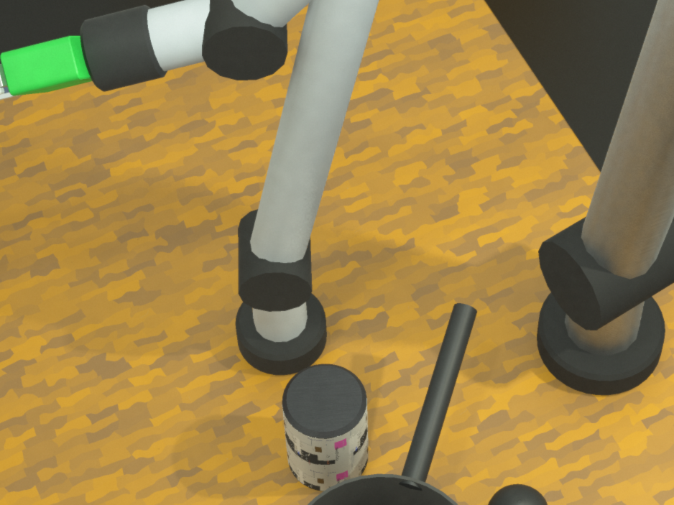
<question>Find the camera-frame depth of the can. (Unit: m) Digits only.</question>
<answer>1.64</answer>
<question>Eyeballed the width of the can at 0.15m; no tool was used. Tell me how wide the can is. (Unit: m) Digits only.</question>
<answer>0.07</answer>
